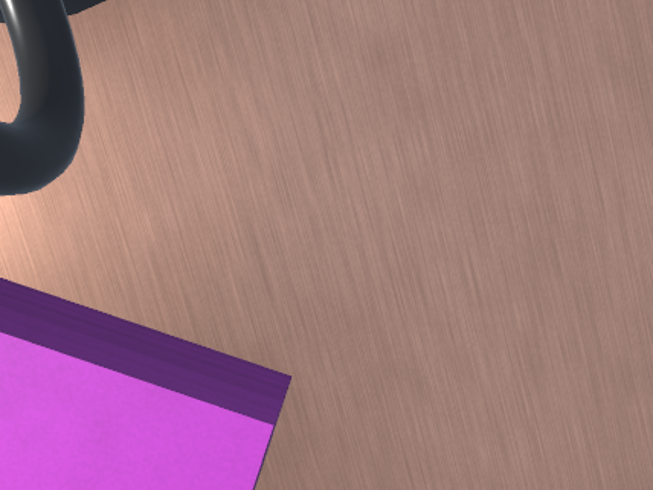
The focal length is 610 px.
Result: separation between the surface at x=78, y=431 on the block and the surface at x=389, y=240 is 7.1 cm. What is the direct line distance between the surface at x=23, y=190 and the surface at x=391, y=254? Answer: ~7.2 cm.
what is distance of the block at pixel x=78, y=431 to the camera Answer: ~10.7 cm.
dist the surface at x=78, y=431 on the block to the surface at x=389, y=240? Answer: 7.1 cm.
